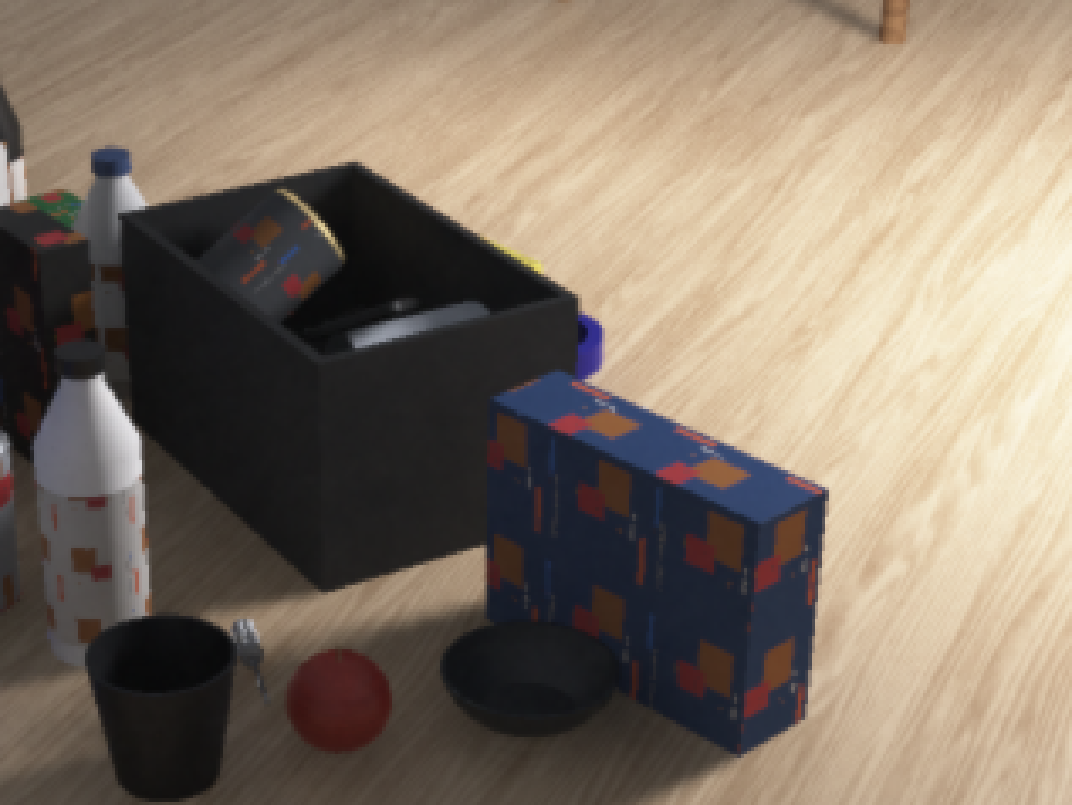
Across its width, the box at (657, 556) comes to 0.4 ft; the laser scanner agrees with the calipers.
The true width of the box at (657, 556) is 0.4 ft.
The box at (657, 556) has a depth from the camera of 3.9 ft.
